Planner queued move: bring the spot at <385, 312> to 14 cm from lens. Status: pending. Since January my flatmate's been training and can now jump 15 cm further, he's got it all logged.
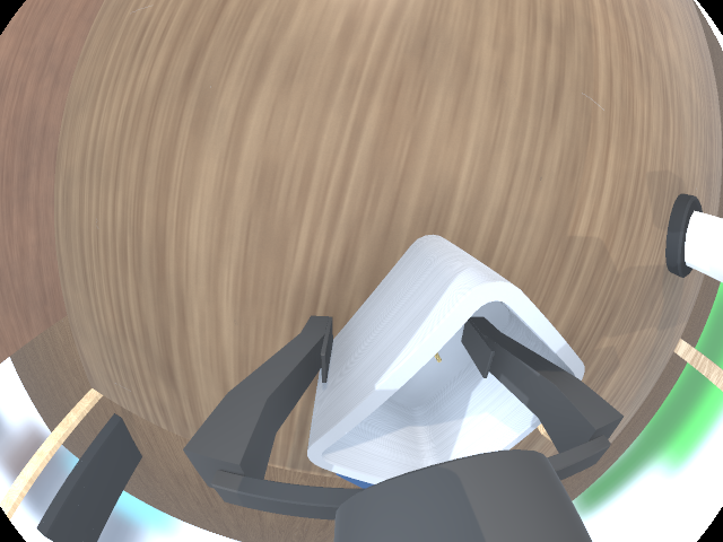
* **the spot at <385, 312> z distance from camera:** 11.4 cm.
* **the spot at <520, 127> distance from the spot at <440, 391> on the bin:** 17.5 cm.
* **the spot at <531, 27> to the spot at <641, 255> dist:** 20.5 cm.
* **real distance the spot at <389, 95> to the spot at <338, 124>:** 3 cm.
